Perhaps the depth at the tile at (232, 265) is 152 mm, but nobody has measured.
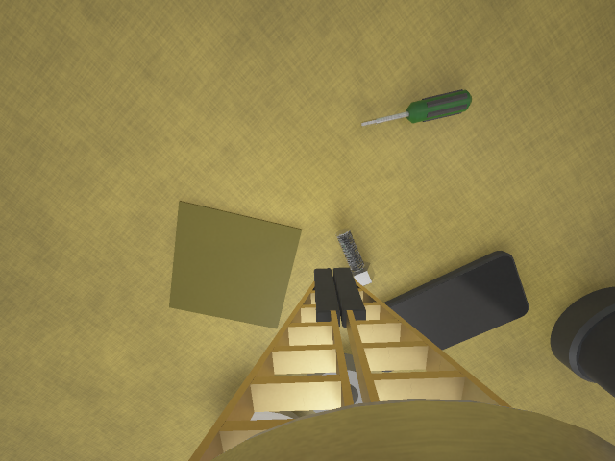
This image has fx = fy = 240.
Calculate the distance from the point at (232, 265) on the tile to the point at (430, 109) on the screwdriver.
~183 mm
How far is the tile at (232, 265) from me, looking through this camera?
~201 mm
